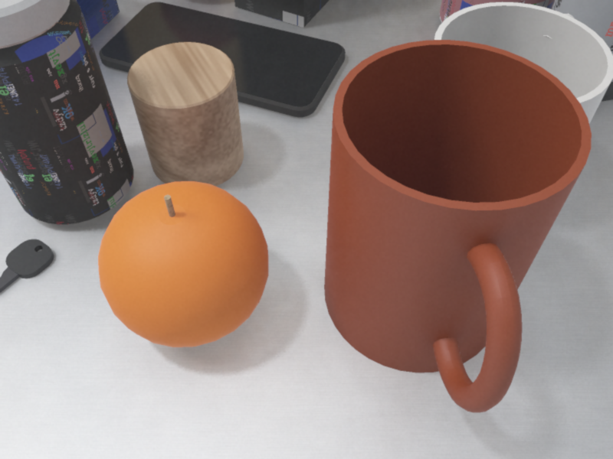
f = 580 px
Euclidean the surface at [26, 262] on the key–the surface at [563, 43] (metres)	0.284
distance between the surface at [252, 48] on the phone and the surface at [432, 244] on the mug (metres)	0.251
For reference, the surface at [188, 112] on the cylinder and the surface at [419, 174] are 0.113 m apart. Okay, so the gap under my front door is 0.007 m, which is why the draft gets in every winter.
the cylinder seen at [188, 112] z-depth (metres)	0.276
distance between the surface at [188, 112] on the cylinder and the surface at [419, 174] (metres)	0.113
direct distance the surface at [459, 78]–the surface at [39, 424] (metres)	0.22
